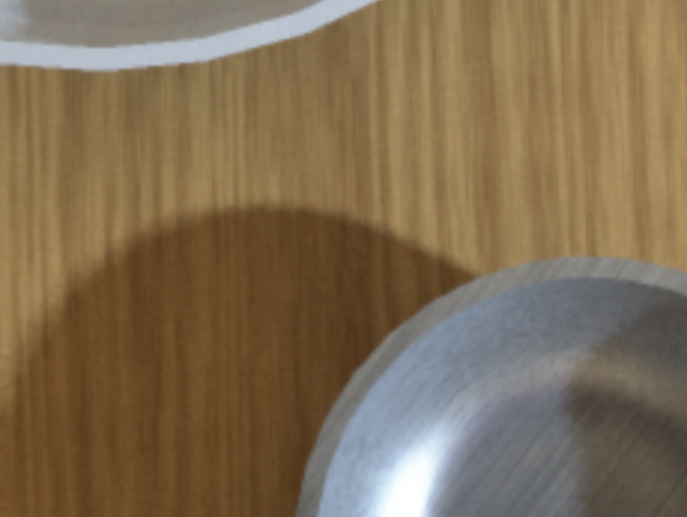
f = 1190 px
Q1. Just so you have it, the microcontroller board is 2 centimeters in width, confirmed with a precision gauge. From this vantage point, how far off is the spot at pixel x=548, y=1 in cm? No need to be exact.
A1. 19 centimeters

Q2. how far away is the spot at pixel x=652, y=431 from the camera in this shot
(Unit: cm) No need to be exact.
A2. 18 centimeters

